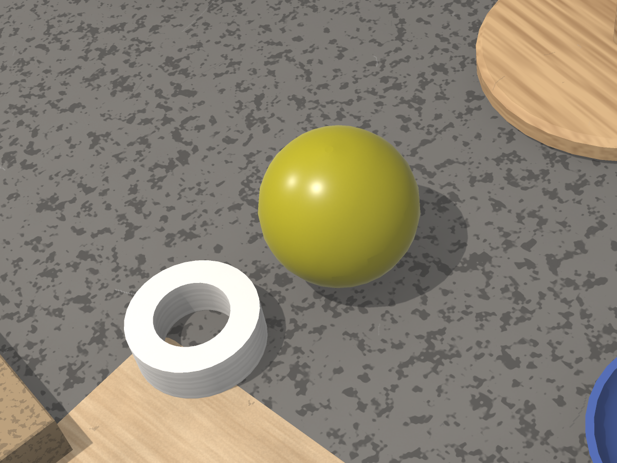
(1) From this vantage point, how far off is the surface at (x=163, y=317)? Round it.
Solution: Approx. 0.44 meters
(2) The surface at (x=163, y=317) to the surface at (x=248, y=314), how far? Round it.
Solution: Approx. 0.04 meters
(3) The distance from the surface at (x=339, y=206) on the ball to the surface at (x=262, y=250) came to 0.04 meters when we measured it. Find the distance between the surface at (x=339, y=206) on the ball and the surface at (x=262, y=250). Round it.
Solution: 0.04 meters
